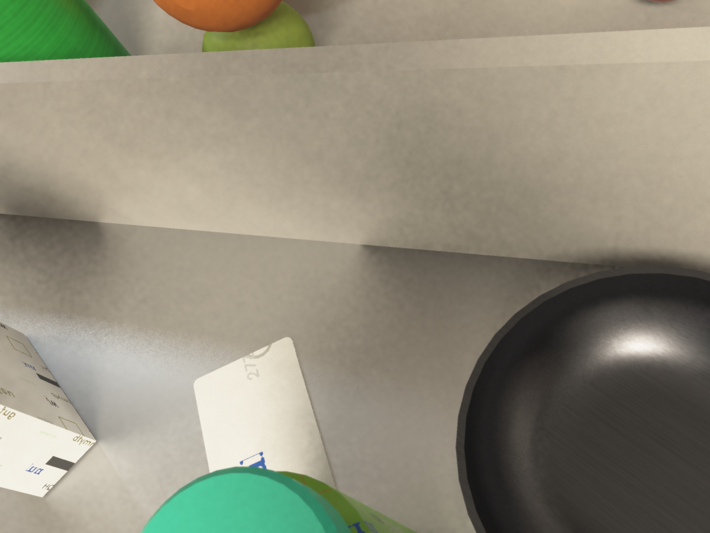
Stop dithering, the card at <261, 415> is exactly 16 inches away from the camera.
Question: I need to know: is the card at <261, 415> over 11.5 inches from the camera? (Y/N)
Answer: Y

